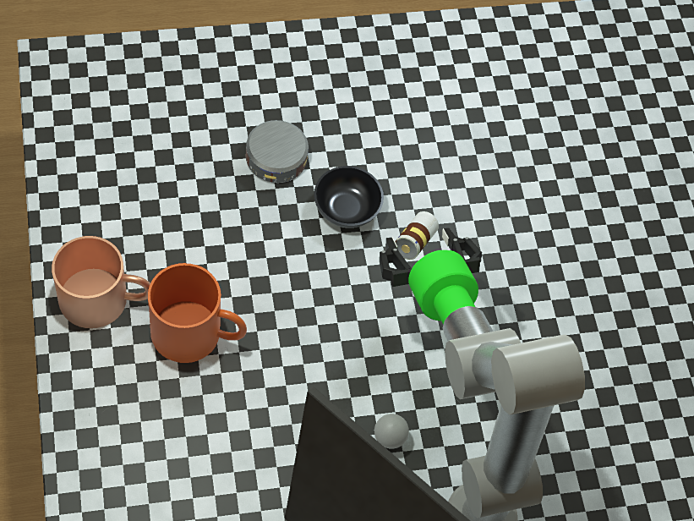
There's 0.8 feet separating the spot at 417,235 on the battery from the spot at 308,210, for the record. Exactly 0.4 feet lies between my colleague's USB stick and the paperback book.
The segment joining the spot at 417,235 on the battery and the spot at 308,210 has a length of 0.8 feet.
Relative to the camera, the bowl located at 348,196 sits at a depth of 6.3 feet.
